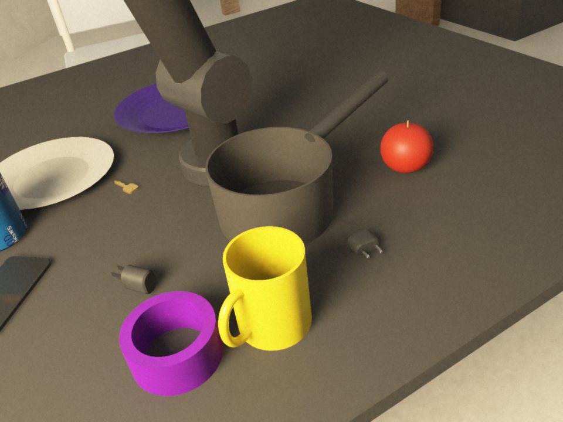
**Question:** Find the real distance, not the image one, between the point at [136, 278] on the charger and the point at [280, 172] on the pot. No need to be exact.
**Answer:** 0.28m

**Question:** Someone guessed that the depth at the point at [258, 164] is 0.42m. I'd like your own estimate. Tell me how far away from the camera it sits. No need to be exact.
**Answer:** 0.8m

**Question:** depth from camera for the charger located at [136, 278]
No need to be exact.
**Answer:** 0.64m

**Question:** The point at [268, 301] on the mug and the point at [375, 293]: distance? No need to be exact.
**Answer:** 0.16m

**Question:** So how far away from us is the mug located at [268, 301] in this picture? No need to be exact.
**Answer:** 0.53m

